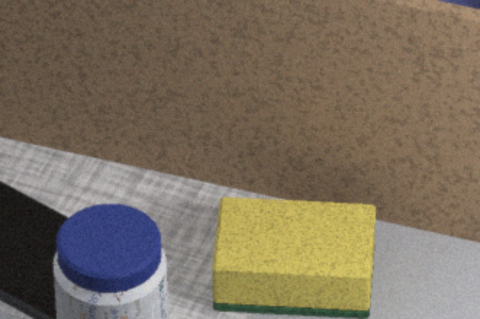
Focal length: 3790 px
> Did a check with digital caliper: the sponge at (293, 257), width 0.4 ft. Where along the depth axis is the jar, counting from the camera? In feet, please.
9
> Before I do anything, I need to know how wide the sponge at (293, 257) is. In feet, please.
0.4
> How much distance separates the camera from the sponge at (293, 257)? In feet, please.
9.5
